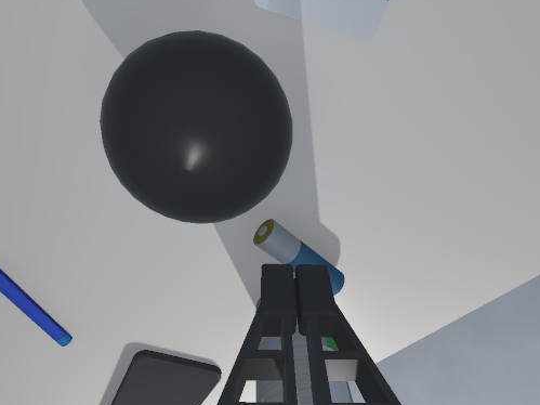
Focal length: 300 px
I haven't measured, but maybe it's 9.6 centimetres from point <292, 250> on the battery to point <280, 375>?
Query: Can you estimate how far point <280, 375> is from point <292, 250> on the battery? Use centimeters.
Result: 10.5
